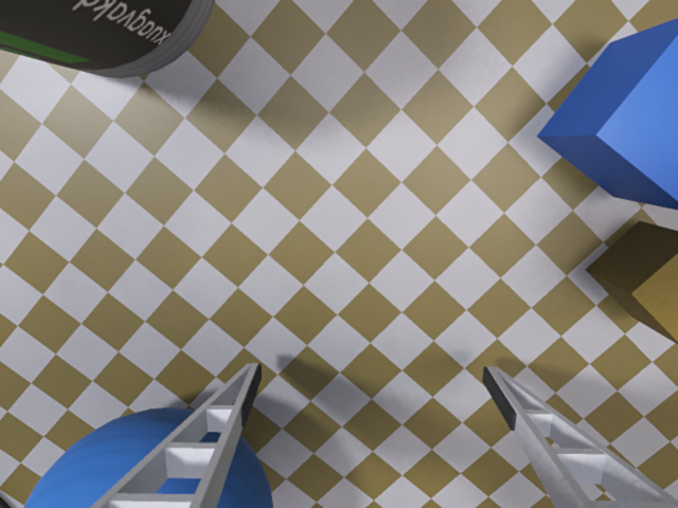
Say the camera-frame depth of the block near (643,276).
Depth: 11.7 cm.
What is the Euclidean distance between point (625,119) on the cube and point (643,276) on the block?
Roughly 4.4 cm.
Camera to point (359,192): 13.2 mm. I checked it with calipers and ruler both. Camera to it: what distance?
13.2 mm can't be right. It looks like about 13.2 cm.
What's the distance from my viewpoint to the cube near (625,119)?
9.7 cm.
